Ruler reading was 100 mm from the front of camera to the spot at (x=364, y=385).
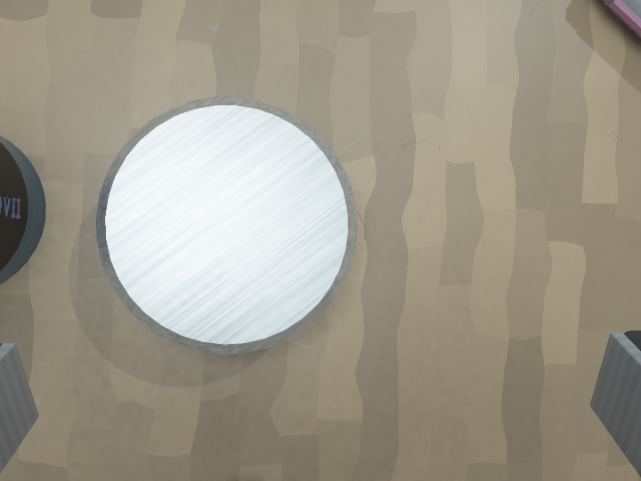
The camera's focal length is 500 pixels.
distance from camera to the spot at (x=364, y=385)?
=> 100 mm
